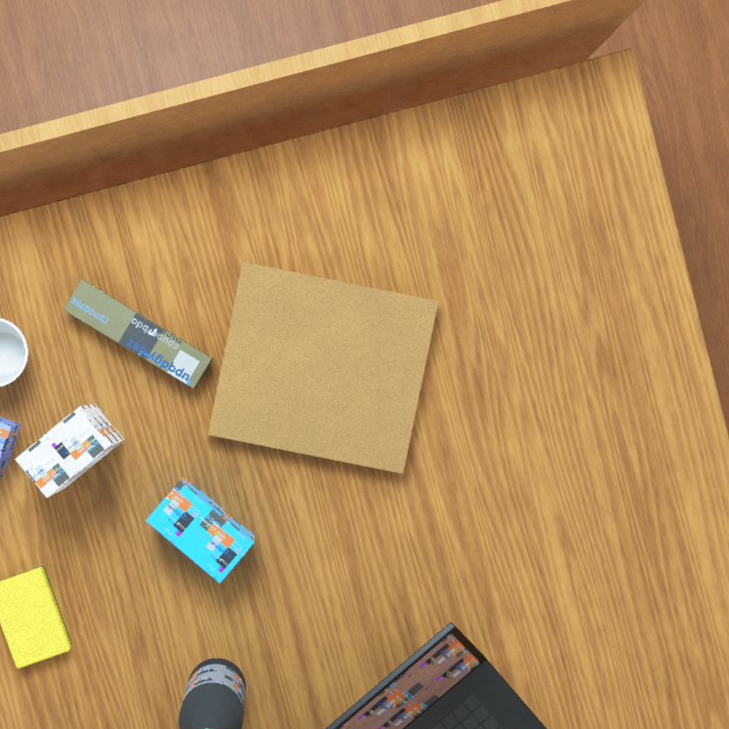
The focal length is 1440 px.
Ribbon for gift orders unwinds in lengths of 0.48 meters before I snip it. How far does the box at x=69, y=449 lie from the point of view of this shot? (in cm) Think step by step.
True span ≈ 6.3 cm
Edges: (53, 429), (86, 469)
Apparent span = √((86 - 53)² + (469 - 429)²) = 52 px
Depth = focal length · true span / apparent span = 1440 · 6.3 / 52 = 174.5 cm
